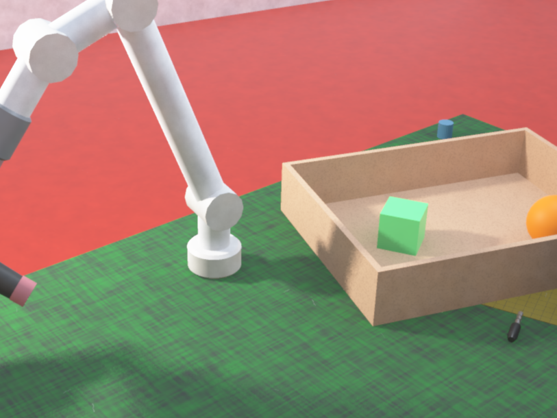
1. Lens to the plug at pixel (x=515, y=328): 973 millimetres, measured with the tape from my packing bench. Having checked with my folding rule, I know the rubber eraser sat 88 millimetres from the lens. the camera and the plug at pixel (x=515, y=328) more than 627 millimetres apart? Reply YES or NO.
YES
